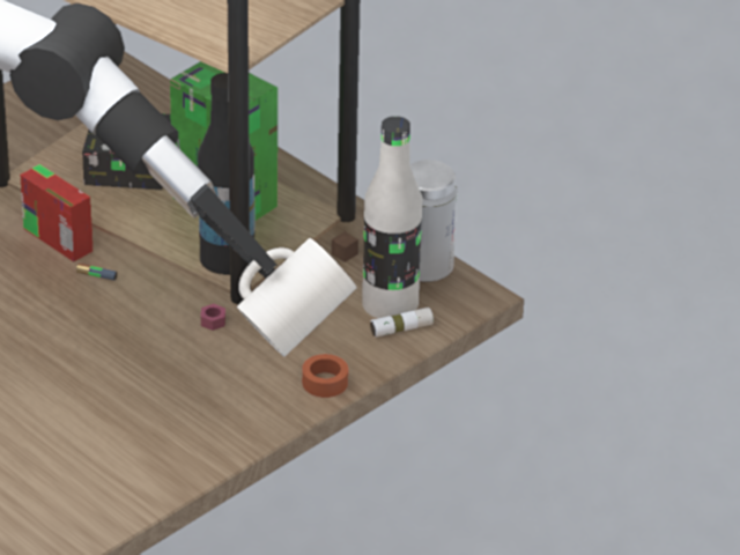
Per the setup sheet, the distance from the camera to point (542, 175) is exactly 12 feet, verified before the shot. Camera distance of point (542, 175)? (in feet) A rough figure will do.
12 feet.
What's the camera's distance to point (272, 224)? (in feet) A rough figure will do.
8 feet.
